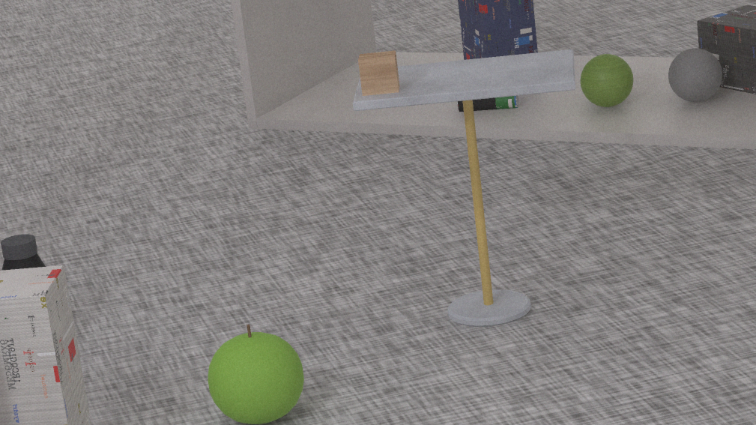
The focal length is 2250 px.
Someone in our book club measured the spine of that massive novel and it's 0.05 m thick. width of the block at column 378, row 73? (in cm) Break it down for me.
Depth ≈ 183.0 cm
Endpoints: (359, 75), (397, 71)
Span in the image = √((397 - 359)² + (75 - 71)²) = 38 px
Physical span = depth × span in the image / focal length = 183.0 × 38 / 2250 = 3.1 cm
